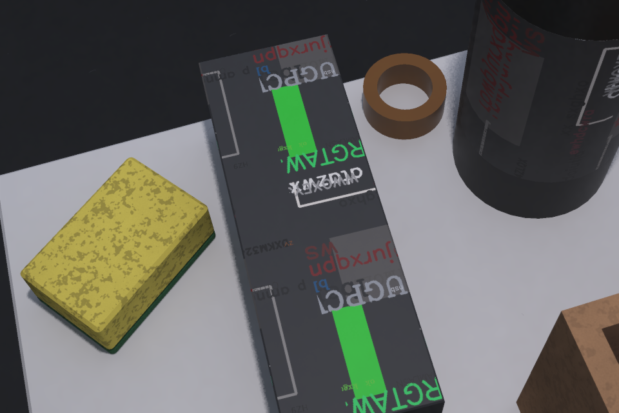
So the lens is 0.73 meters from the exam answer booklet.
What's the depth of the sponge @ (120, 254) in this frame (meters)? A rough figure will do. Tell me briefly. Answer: Depth: 0.48 meters.
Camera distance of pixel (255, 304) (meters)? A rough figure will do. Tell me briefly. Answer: Estimated at 0.43 meters.
